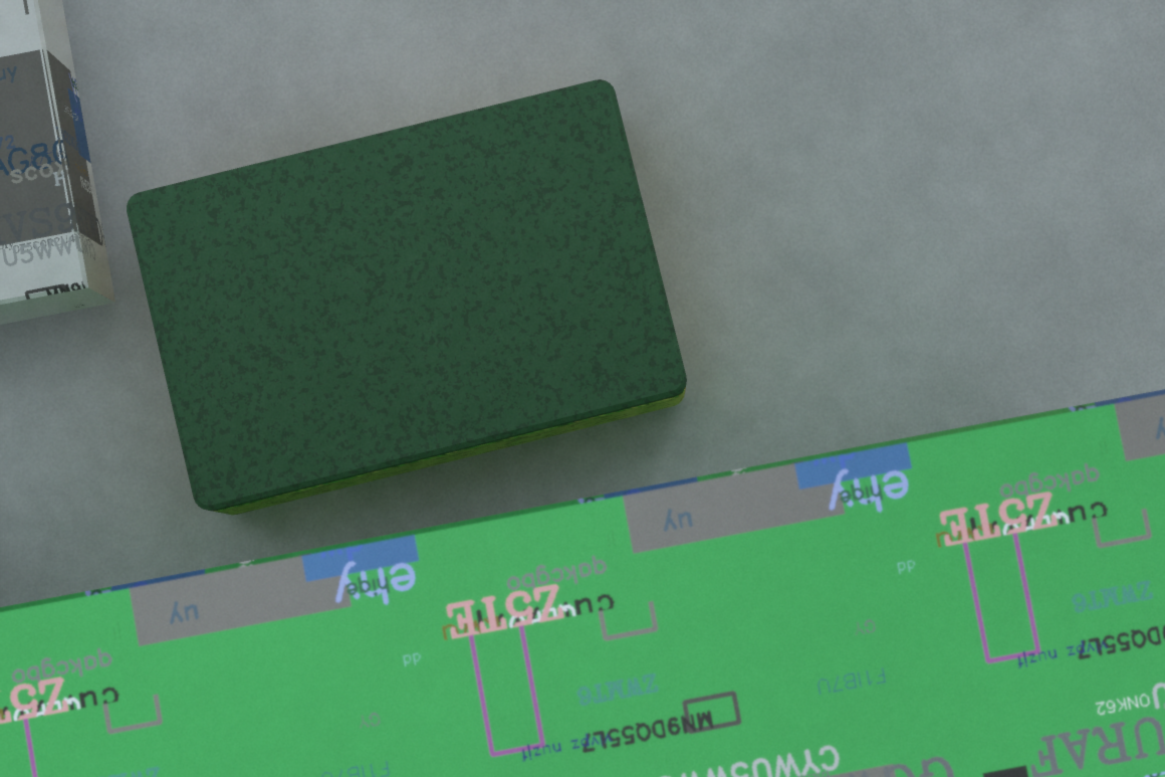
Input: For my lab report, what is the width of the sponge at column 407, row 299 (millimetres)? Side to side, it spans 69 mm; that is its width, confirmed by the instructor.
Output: 69 mm.
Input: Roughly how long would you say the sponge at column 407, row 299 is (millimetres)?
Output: Around 103 mm.
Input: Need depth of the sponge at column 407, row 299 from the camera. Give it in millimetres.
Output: Around 503 mm.
